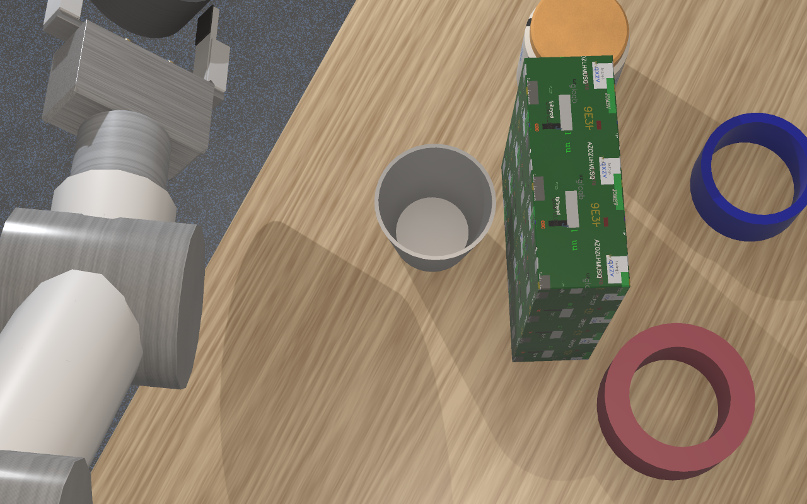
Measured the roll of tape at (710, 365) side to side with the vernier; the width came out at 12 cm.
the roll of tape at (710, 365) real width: 12 cm.
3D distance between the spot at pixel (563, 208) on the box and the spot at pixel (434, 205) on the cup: 25.3 cm.
